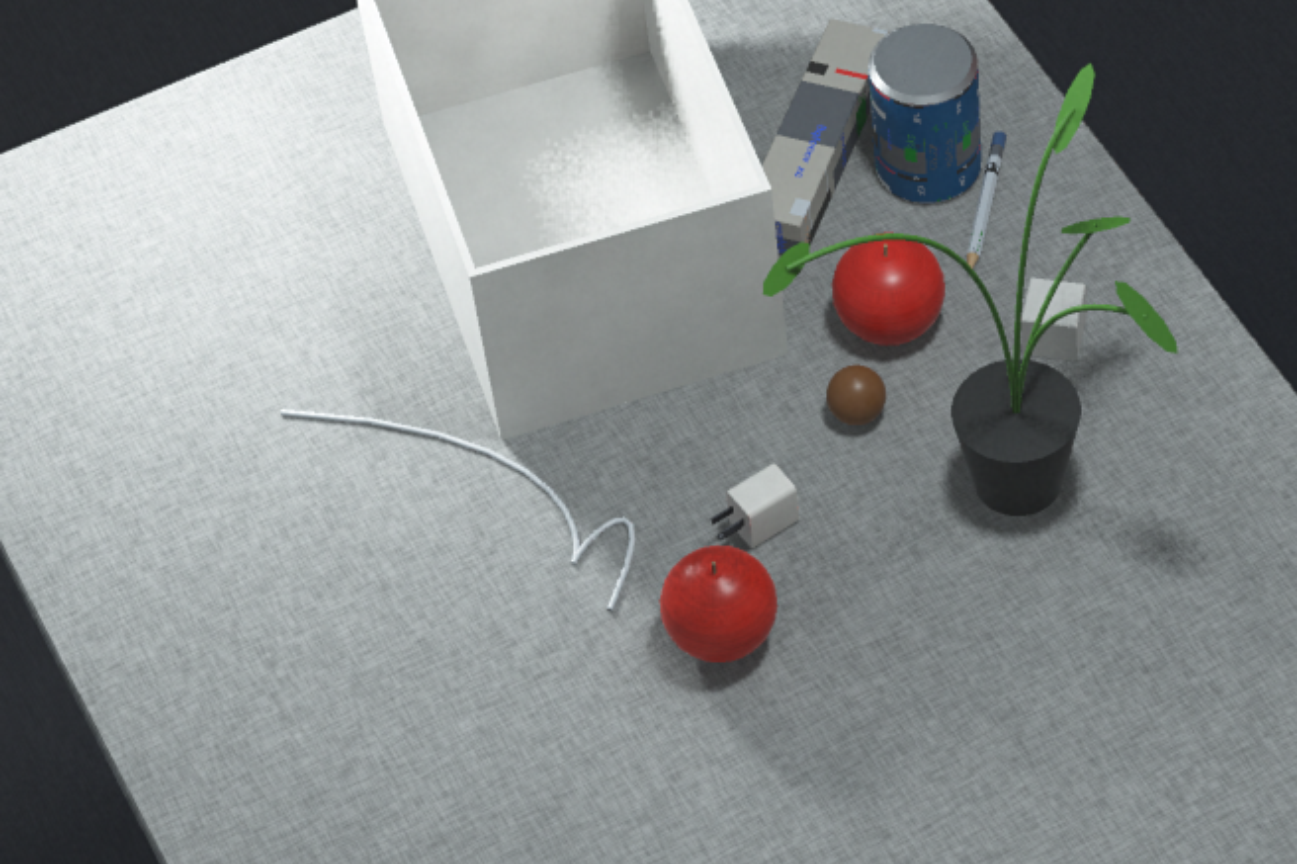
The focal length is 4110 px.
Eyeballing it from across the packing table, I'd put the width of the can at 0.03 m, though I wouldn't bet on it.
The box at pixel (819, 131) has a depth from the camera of 2.83 m.
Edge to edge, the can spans 0.07 m.
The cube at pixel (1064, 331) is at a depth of 2.72 m.
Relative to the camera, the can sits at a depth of 2.76 m.
